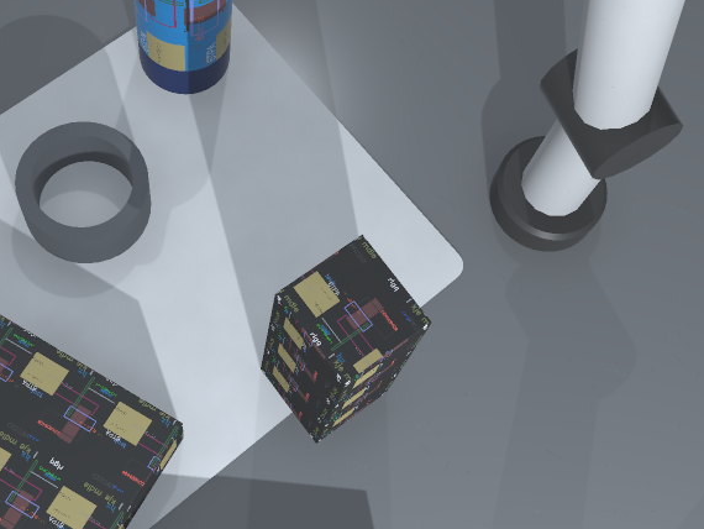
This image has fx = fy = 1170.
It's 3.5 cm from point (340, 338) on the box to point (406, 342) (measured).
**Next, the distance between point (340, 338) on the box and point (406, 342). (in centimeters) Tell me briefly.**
3.5 cm

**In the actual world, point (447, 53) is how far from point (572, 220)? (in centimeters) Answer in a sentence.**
I get 15 cm.

